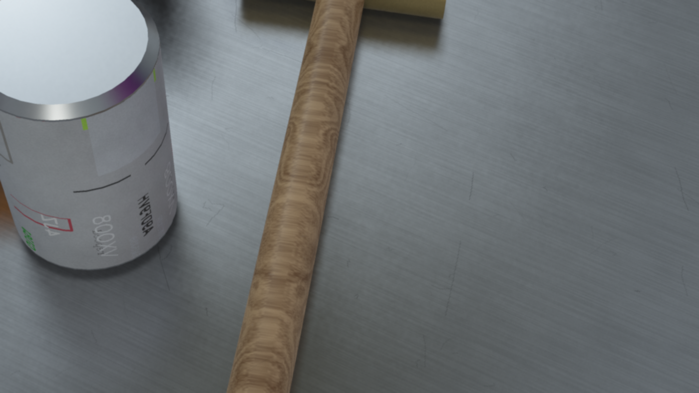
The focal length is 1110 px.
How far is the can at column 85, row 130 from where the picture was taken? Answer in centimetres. 41.3 centimeters
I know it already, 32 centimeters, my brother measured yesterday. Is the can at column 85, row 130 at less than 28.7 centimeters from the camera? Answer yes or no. no
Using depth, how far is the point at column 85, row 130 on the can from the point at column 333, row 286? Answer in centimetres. 10.7 centimeters
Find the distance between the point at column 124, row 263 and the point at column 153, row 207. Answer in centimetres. 2.5 centimeters
